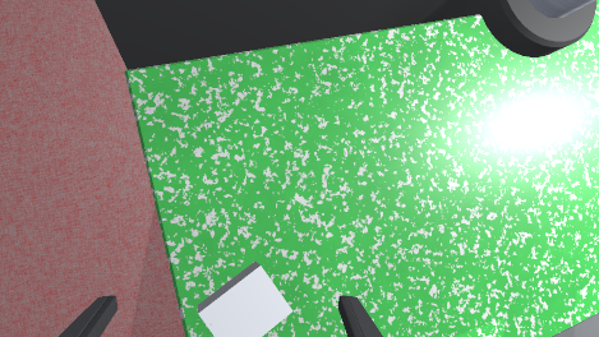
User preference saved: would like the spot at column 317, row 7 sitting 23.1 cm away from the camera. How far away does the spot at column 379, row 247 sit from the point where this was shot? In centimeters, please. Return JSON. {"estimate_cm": 25.1}
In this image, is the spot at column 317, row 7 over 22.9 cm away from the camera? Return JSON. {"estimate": true}
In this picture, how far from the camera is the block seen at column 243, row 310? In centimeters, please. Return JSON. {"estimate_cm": 20.1}
